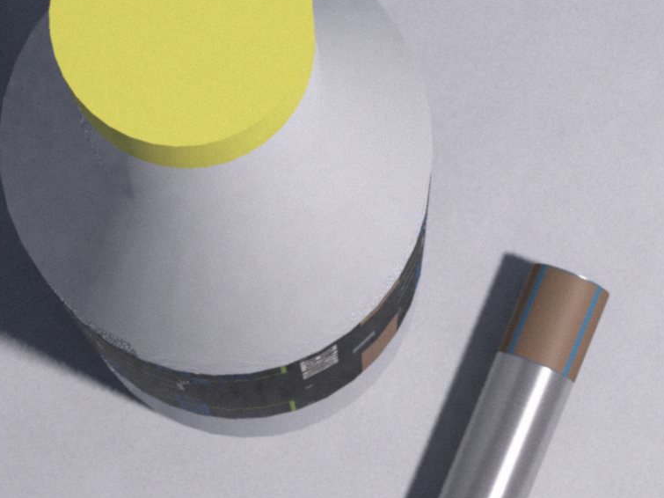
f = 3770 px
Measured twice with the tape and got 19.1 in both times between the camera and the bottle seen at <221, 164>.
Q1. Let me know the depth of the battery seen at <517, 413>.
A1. About 27.3 in.

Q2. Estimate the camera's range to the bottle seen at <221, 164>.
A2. 19.1 in.

